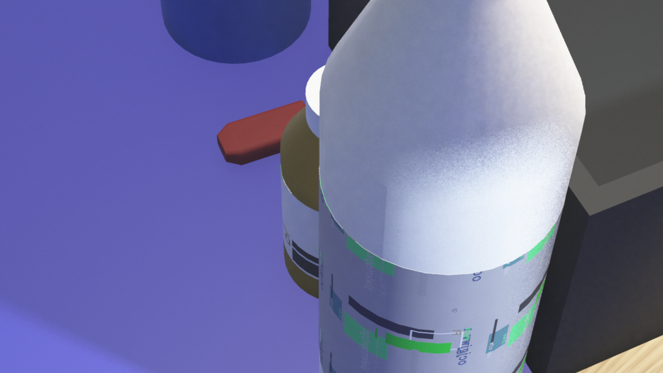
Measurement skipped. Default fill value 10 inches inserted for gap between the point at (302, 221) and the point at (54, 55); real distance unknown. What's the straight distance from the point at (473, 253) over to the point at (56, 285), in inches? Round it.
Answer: 9 inches
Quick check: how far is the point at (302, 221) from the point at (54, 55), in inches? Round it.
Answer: 7 inches
